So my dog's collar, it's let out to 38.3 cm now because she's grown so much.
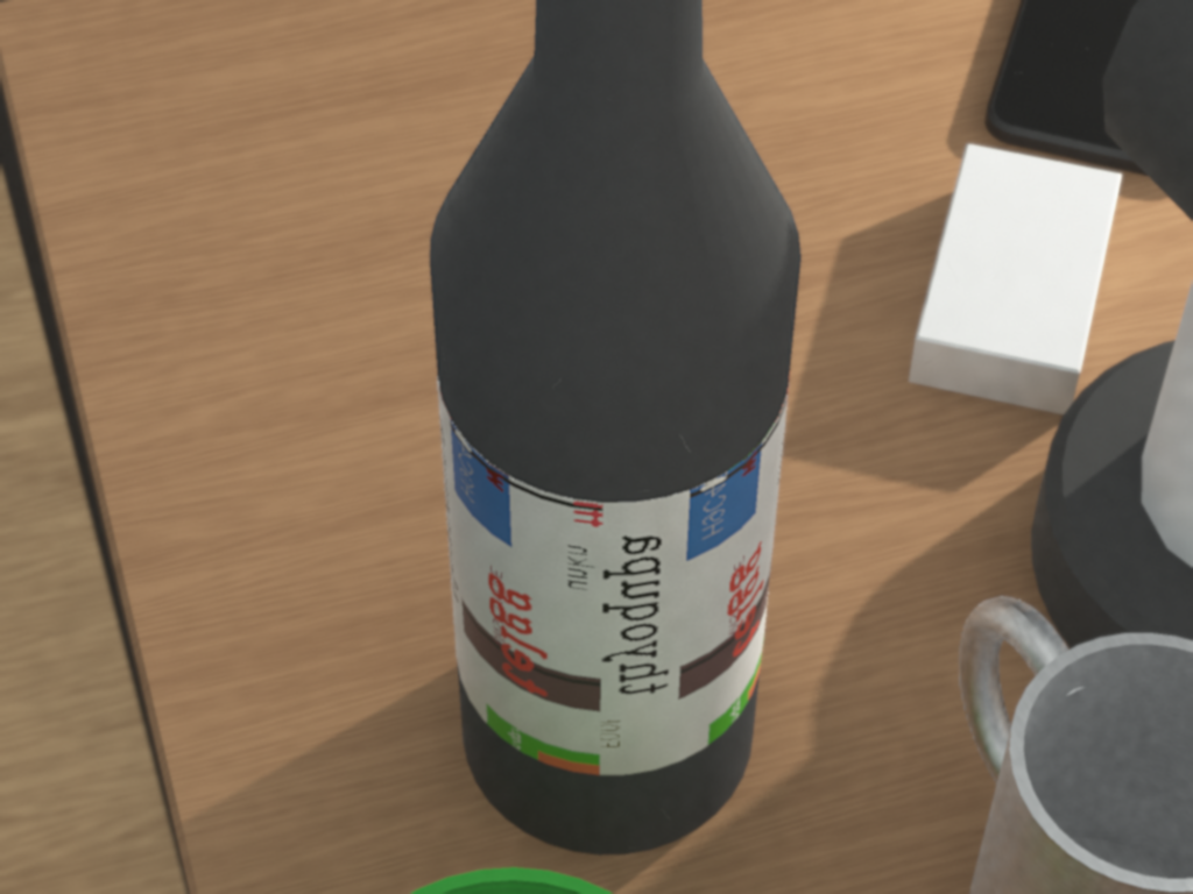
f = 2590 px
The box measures 4.6 cm across.
